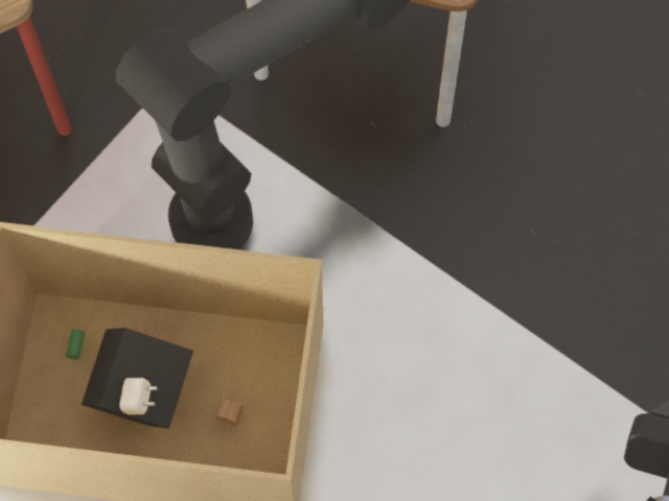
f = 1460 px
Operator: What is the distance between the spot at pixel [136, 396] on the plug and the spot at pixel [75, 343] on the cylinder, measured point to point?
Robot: Straight line: 0.6 ft.
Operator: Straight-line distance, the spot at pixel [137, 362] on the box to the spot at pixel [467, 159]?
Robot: approx 4.2 ft
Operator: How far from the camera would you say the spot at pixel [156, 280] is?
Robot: Approximately 5.9 ft.
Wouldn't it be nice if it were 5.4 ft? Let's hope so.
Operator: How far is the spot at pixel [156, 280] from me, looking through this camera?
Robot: Depth: 5.9 ft.
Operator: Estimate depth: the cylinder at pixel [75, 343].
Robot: I'd estimate 6.1 ft.
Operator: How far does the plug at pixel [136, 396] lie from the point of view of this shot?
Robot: About 5.5 ft.
